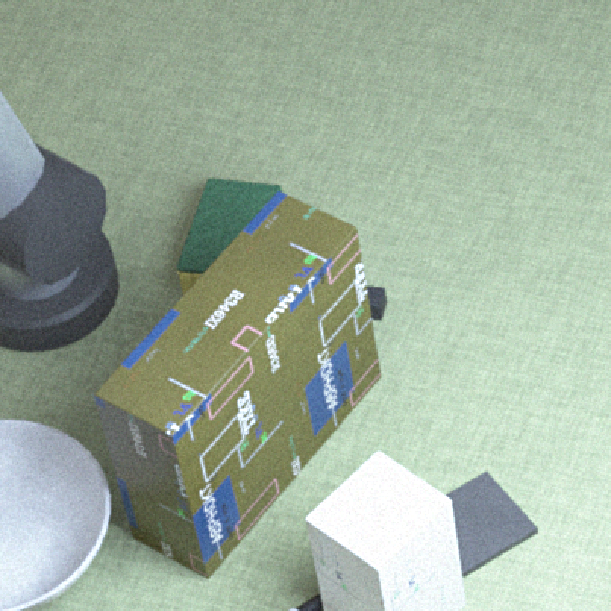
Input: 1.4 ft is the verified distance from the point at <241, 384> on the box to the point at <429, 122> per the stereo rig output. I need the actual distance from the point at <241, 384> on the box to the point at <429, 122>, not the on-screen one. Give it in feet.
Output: 1.4
